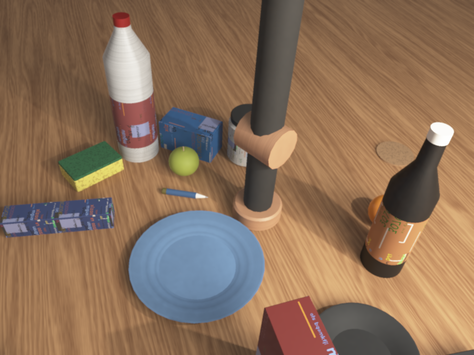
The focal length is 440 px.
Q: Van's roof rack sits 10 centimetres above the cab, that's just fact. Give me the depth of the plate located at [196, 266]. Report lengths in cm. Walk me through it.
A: Physical size ≈ 23.1 cm
Edges: (129, 266), (264, 266)
Size in the image = 264 - 129 = 135 px
Distance from the camera = focal length × physical size / size in the image = 440 × 23.1 / 135 = 75.3 cm
